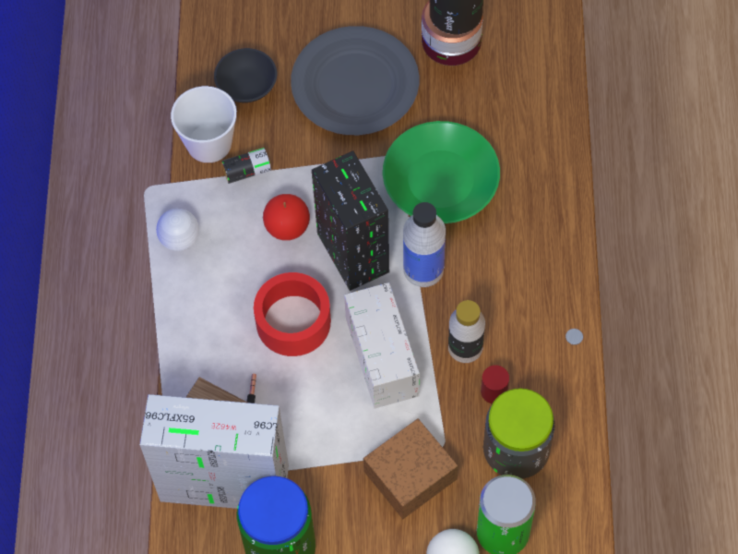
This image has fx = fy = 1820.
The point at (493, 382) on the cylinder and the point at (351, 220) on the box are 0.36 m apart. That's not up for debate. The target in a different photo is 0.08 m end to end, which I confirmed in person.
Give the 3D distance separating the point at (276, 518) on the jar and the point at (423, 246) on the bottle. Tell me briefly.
0.54 m

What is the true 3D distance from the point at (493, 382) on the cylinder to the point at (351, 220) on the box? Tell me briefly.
0.36 m

